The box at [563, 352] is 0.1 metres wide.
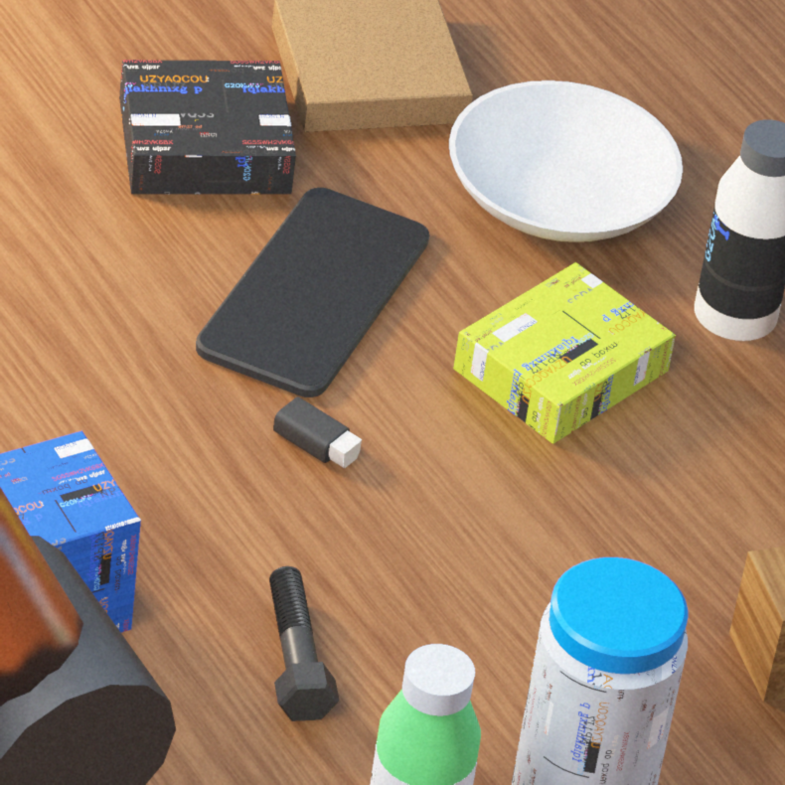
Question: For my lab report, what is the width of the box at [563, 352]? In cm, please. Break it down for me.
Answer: Real span = 10.0 cm (as stated)
Answer: 10.0 cm
